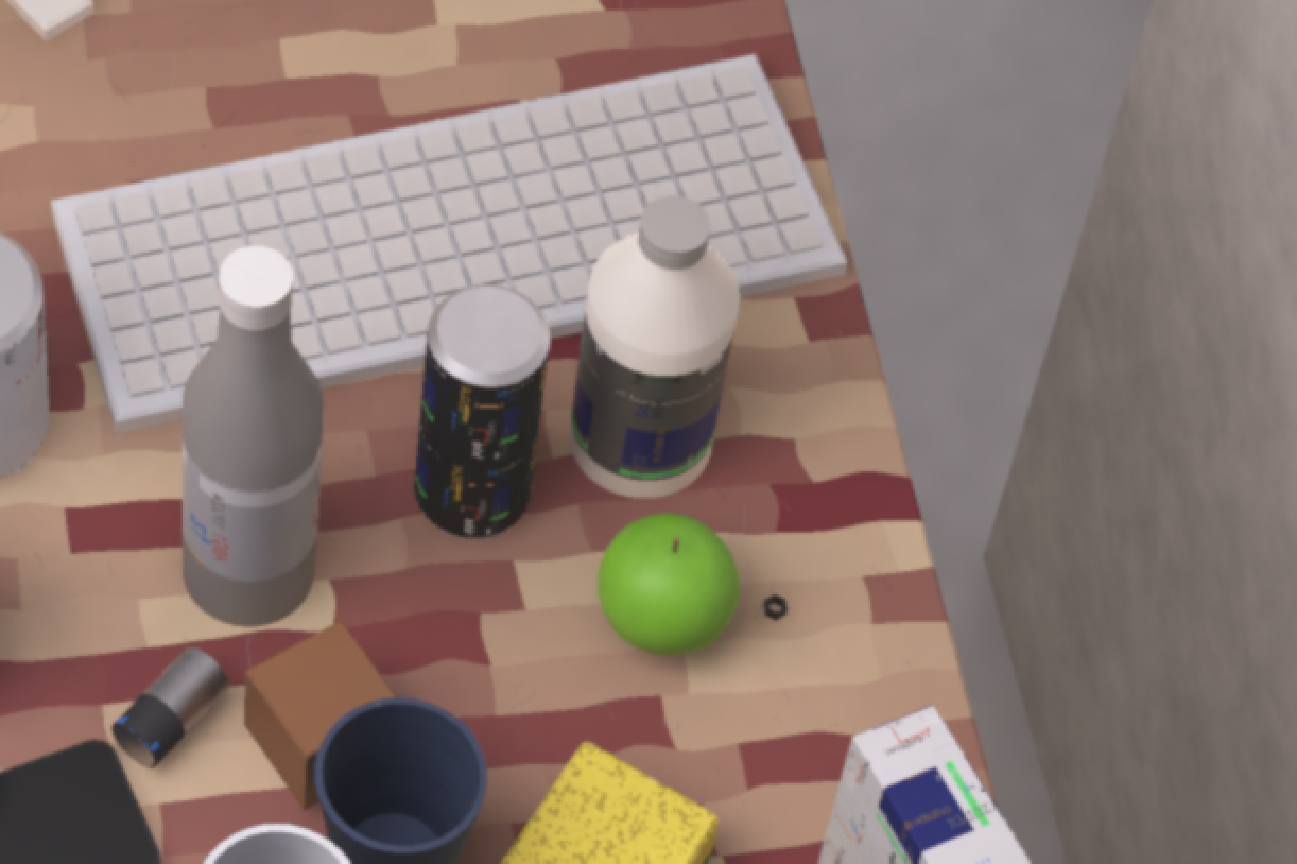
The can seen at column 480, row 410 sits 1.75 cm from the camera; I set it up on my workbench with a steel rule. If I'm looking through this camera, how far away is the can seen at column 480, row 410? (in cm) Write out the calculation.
1.75 cm can't be right, so I'll go by the picture.
Real size ≈ 5.3 cm
Opposite edges: (420, 406), (541, 417)
Apparent size = sqrt((541 - 420)^2 + (417 - 406)^2) = 121 px
Focal length ≈ 4000 px
Depth = focal length * real size / apparent size = 4000 * 5.3 / 121 = 175.2 cm
